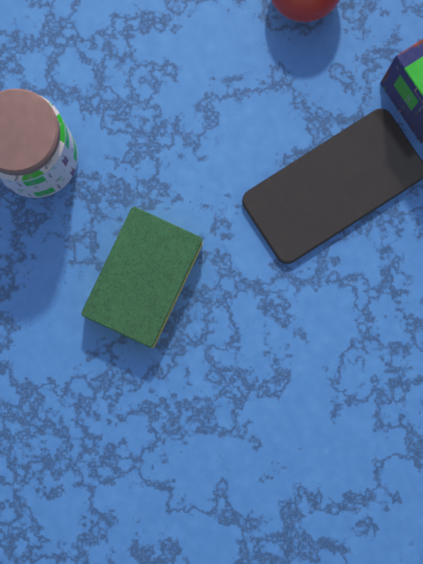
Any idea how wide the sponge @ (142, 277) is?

About 7.2 centimetres

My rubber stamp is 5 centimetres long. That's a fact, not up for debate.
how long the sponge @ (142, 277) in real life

About 10.8 centimetres

